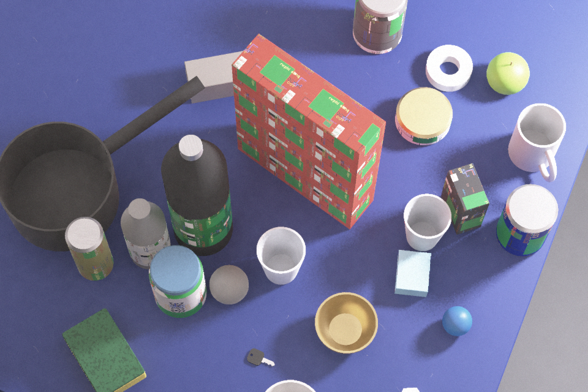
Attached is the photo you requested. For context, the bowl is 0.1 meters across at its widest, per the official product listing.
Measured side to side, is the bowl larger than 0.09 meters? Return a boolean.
True
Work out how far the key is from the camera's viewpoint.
2.29 meters
